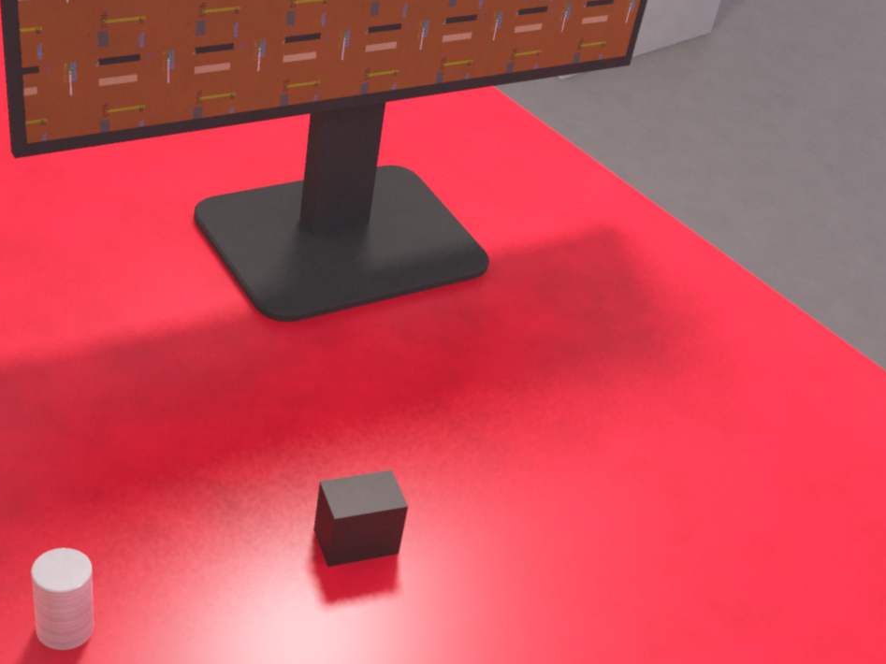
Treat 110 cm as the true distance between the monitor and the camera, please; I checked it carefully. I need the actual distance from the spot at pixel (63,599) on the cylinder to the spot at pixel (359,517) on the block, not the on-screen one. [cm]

around 20.8 cm

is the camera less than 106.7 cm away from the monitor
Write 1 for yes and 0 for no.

0

